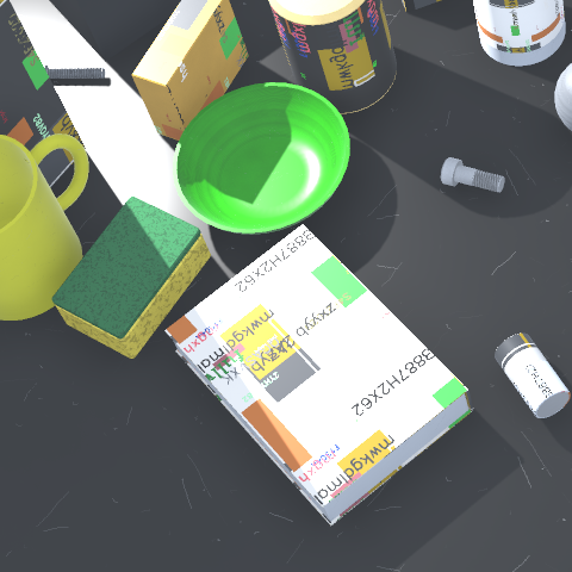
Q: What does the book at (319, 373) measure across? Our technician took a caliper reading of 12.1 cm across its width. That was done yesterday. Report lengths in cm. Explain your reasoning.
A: True size ≈ 12.1 cm (your figure)
Answer: 12.1 cm
